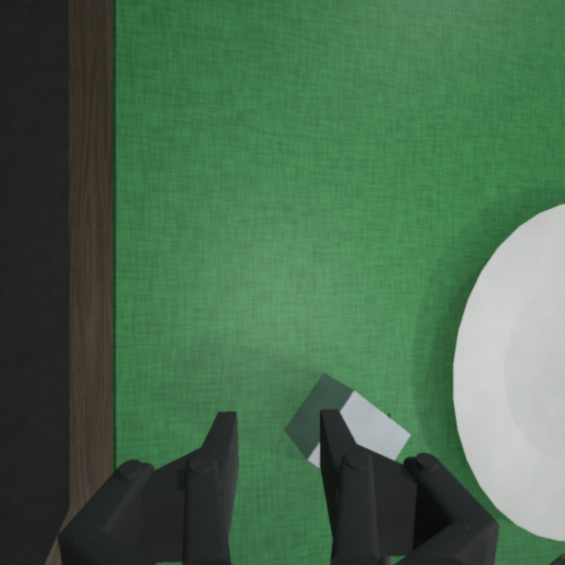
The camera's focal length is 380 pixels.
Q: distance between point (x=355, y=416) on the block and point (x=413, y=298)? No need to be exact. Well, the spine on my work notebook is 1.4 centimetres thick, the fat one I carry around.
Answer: 10 centimetres.
